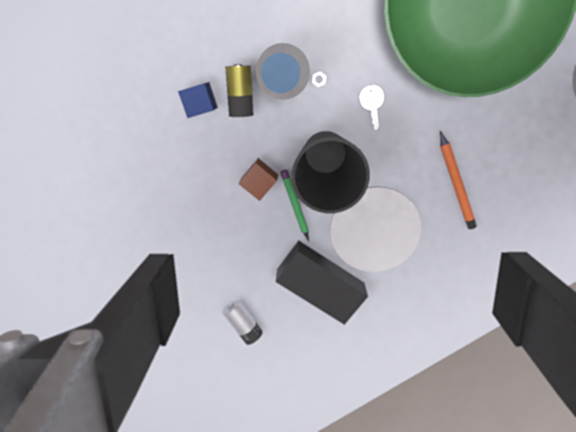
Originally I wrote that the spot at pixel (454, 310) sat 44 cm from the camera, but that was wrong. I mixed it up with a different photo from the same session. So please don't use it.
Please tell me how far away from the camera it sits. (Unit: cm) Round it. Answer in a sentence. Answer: I'd estimate 56 cm.
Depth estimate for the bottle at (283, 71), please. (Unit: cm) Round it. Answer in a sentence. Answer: I'd say 35 cm.
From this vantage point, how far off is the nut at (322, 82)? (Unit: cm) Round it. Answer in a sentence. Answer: The camera is 47 cm from the nut at (322, 82).
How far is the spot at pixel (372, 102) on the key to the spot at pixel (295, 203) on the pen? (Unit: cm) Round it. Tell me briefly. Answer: Approximately 14 cm.
